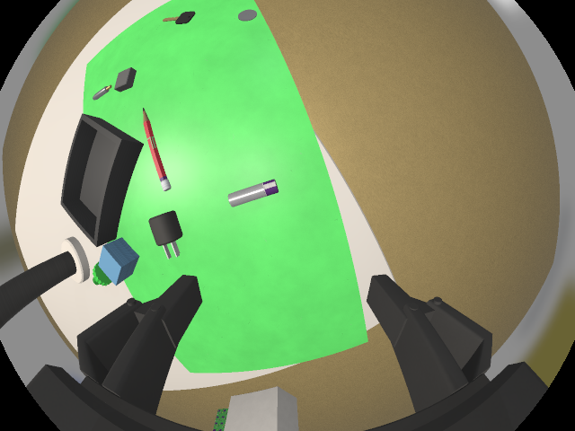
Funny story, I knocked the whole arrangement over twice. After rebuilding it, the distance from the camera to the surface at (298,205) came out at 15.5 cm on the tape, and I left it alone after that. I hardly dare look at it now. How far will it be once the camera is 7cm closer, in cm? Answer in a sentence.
Going by the figure you gave, it's 8.5cm.
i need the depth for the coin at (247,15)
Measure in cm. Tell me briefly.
11.8cm from the camera.
